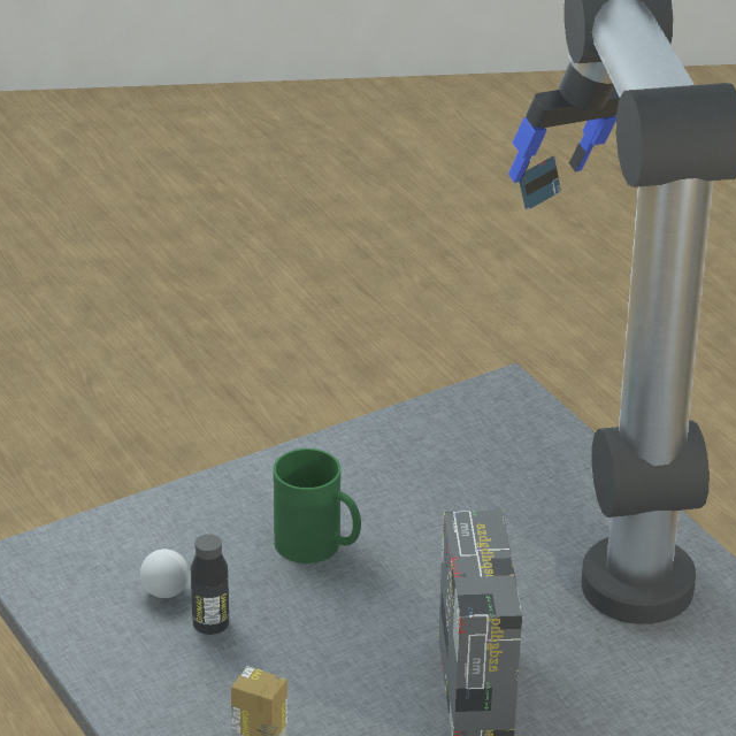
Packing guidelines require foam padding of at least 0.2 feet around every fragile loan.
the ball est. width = 0.2 feet
